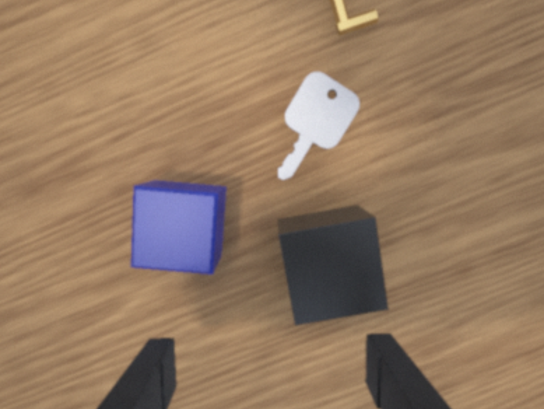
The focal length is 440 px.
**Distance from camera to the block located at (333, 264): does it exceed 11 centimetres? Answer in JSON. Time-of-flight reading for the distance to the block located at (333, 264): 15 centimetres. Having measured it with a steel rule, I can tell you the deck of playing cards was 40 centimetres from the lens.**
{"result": true}

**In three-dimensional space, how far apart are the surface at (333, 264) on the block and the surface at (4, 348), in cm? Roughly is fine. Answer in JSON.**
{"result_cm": 15}

